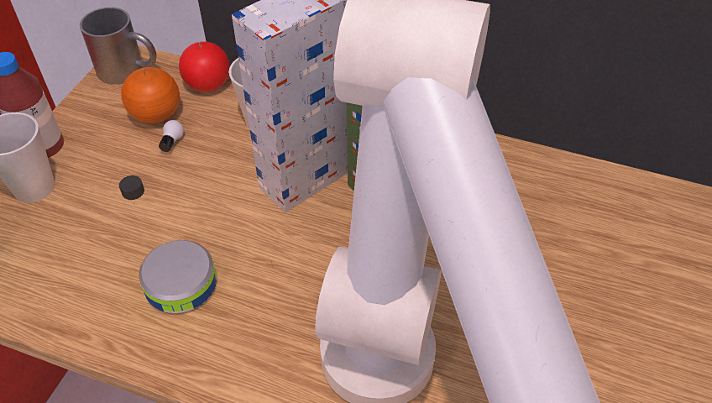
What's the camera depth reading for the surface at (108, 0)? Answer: 261 cm
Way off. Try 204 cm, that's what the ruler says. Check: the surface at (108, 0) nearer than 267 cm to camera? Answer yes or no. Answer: Yes
